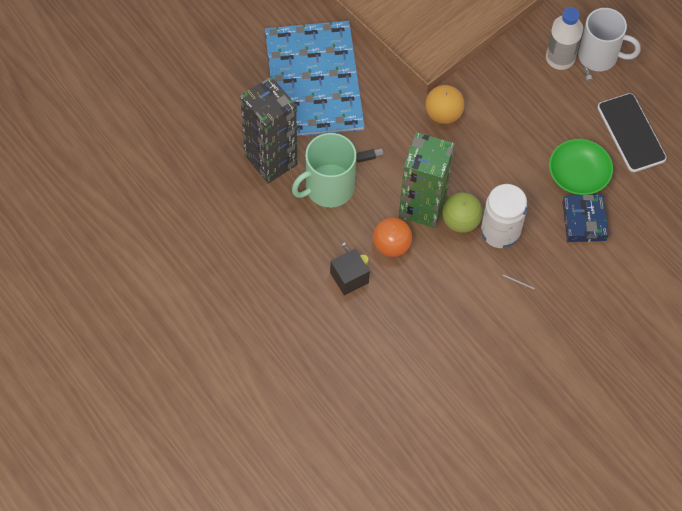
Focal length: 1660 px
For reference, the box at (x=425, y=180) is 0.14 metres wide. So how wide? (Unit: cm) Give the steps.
Actual size ≈ 14.0 cm (your figure)
No estimate is needed, so the answer is 14.0 cm.
